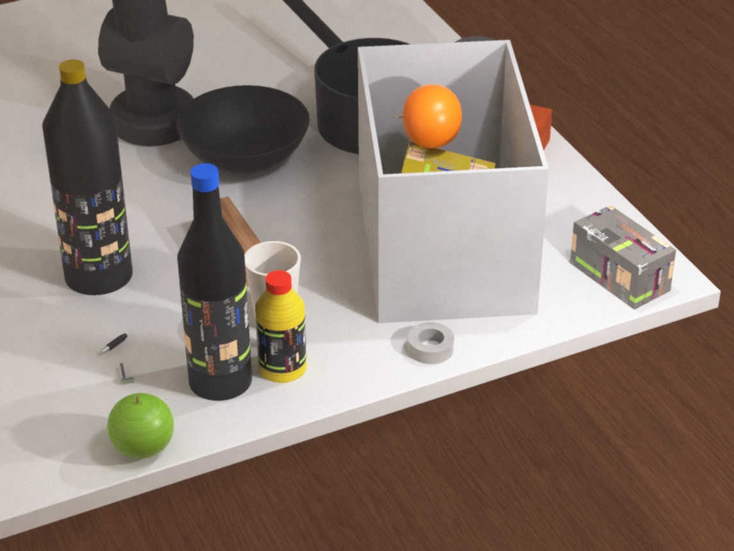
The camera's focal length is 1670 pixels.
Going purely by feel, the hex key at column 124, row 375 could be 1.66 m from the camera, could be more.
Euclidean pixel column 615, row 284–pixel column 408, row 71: 0.39 m
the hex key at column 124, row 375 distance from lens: 1.99 m
